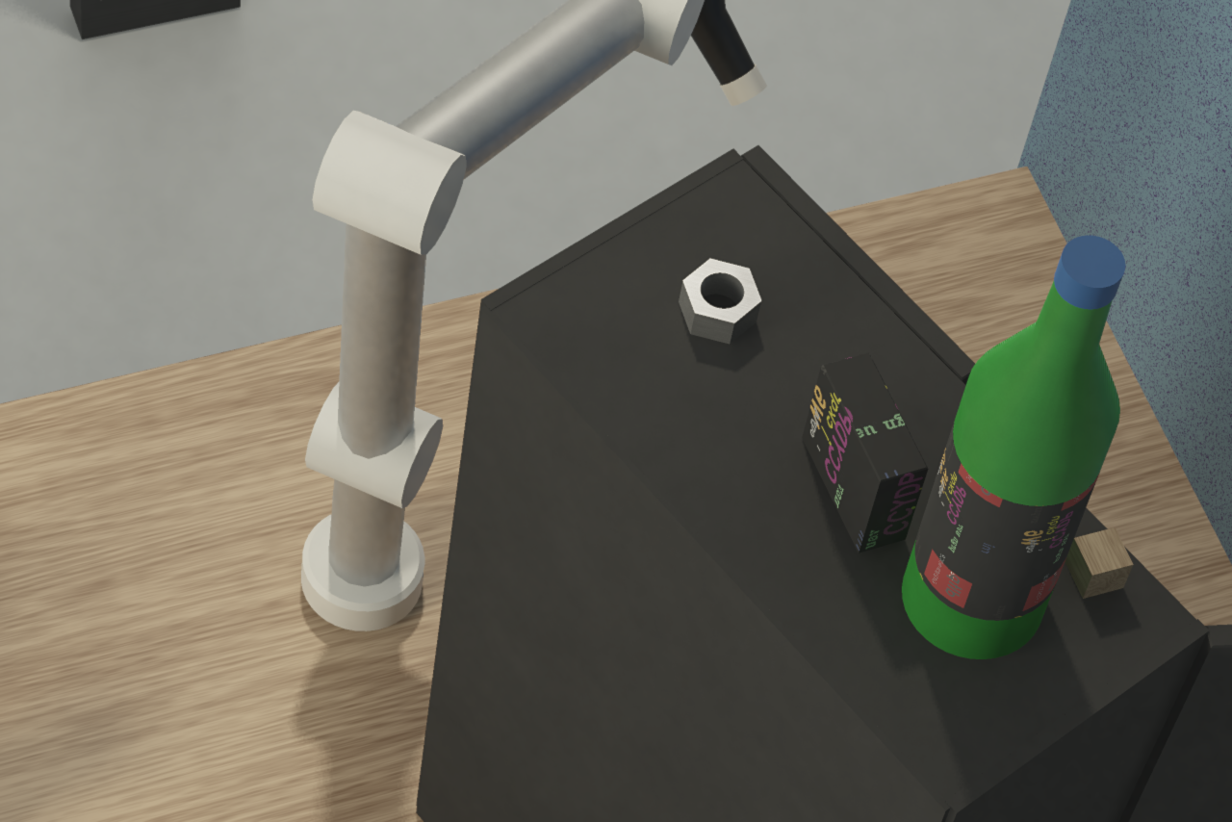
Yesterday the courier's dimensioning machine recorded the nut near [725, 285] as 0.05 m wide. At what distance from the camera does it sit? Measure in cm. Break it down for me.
Physical span ≈ 5.0 cm (as stated)
Endpoints: (681, 291), (758, 311)
Apparent span = √((758 - 681)² + (311 - 291)²) = 80 px
Focal length ≈ 3690 px
Depth = focal length · physical span / apparent span = 3690 · 5.0 / 80 = 230.6 cm
